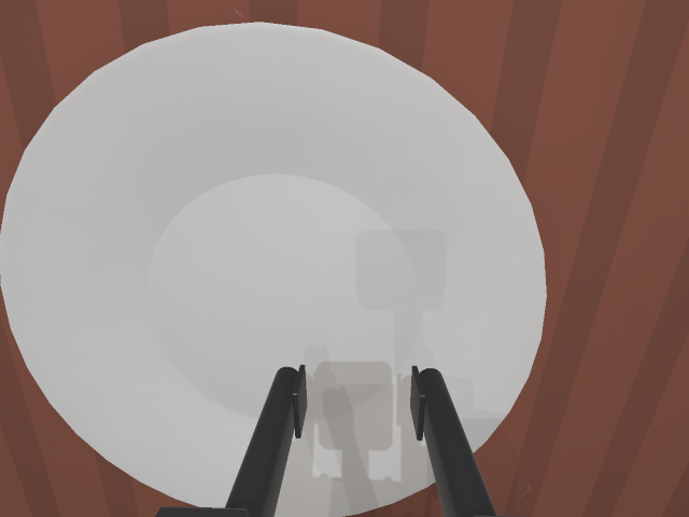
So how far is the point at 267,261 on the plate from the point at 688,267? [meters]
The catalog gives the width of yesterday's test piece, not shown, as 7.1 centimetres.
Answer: 0.212
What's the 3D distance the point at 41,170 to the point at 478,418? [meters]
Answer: 0.227
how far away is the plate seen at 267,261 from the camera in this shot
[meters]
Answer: 0.158
